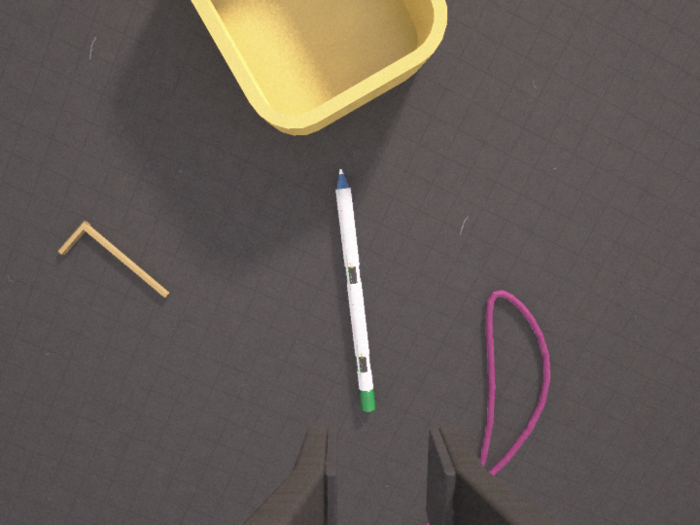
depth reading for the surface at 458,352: 30 centimeters
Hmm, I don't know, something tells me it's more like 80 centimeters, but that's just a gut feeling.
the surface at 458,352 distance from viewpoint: 30 centimeters
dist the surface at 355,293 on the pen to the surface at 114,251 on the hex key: 14 centimeters
